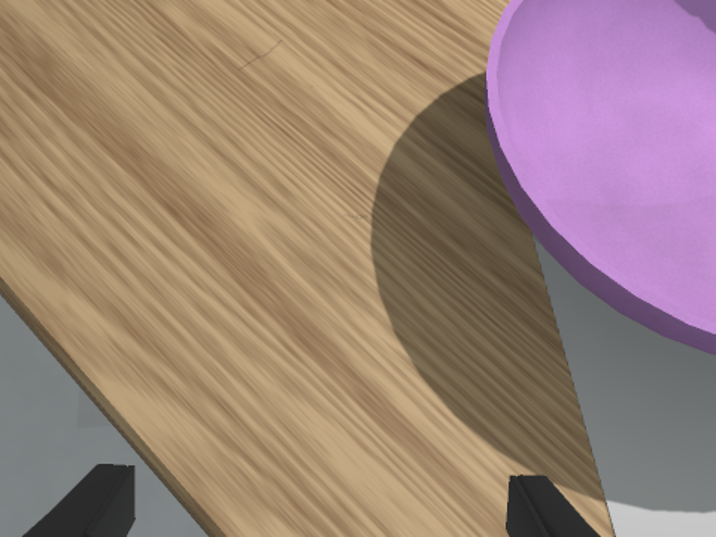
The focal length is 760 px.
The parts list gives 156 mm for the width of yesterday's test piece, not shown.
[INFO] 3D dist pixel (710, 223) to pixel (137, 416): 182 mm
